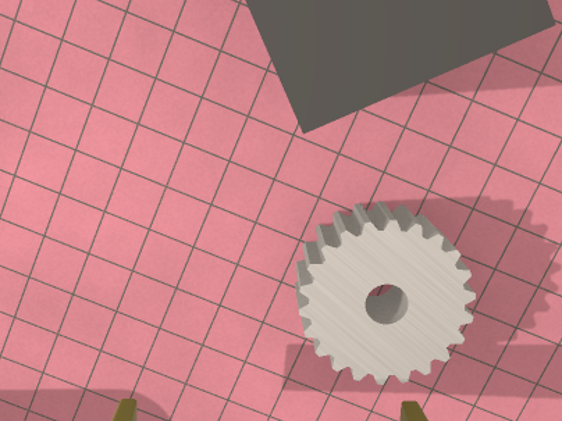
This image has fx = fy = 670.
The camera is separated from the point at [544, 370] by 190 millimeters.
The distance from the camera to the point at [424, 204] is 177 millimeters.
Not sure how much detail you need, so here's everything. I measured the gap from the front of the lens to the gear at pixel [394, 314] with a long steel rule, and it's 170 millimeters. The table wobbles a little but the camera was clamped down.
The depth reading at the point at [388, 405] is 192 millimeters.
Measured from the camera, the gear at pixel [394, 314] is 170 millimeters away.
